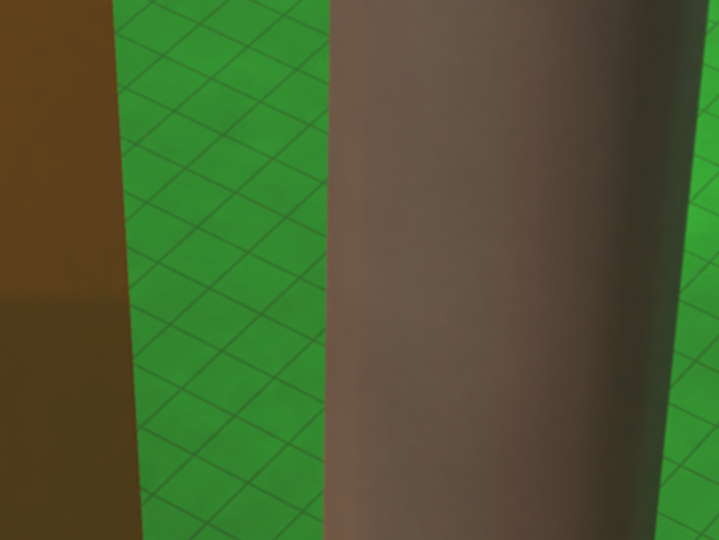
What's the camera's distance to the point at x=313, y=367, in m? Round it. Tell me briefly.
2.52 meters or so.

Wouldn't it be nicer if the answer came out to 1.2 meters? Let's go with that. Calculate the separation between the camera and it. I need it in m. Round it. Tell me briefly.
Its depth is about 2.52 meters.

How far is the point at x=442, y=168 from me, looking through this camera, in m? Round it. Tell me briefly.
It's about 0.76 meters away.

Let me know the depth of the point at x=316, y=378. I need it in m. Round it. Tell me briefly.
It's 2.51 meters away.

